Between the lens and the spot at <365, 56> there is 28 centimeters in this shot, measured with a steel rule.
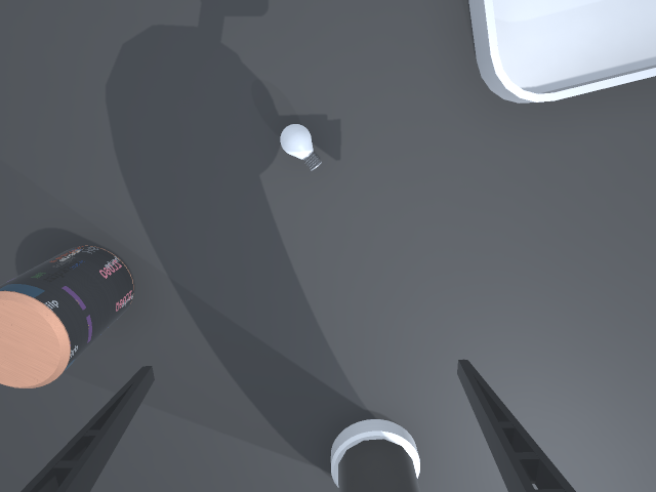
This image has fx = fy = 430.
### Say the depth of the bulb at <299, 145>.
27.7 centimeters

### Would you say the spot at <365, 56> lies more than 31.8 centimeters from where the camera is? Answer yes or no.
No

